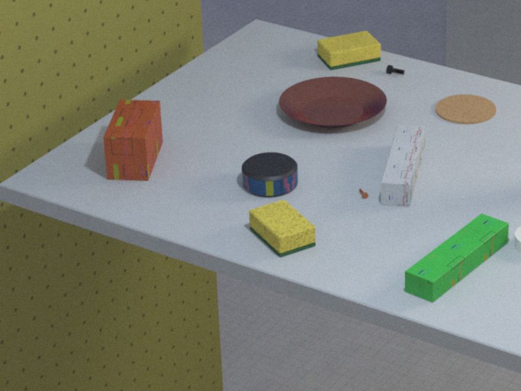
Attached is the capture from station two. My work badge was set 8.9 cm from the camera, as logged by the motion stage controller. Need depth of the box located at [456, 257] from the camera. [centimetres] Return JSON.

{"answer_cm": 234}

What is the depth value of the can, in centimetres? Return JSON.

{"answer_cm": 254}

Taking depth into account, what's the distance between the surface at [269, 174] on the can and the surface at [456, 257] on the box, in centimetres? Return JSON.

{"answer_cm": 36}

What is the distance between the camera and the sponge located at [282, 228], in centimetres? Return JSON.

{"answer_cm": 241}

